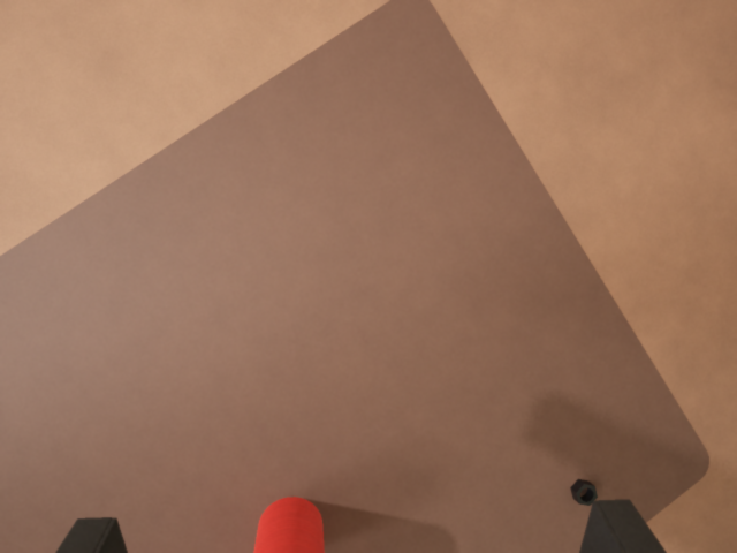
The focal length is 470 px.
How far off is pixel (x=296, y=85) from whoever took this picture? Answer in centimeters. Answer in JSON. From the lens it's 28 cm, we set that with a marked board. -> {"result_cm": 28}
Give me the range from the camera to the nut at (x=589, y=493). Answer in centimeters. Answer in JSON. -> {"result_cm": 31.8}
